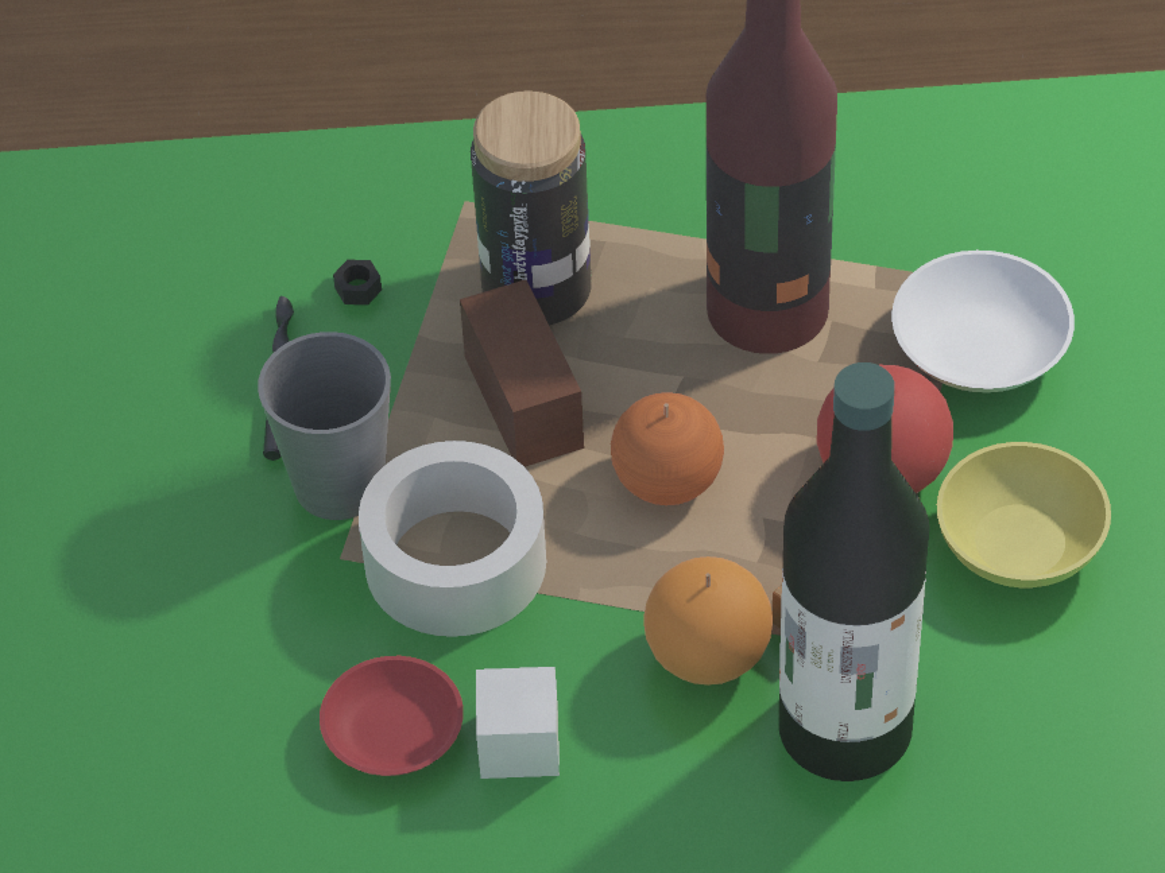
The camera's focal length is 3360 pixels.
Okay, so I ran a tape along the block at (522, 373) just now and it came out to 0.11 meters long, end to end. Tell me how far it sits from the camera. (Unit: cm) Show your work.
True size = 11.0 cm, as given
Opposite edges: (484, 292), (560, 454)
Apparent size = √((560 - 484)² + (454 - 292)²) = 179 px
Distance = focal length × true size / apparent size = 3360 × 11.0 / 179 = 206.5 cm
